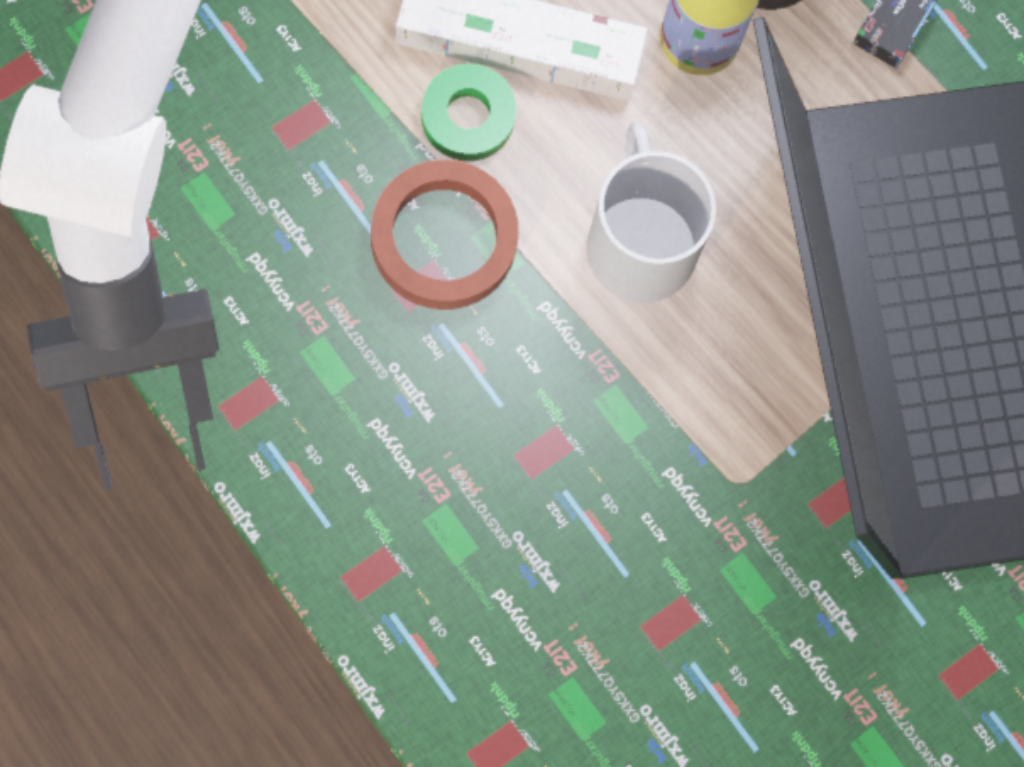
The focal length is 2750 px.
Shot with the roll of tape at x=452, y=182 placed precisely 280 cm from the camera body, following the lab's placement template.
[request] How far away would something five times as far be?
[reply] 1400 cm
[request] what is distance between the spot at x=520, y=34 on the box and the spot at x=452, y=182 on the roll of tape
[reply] 17 cm
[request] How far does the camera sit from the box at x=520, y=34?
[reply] 283 cm
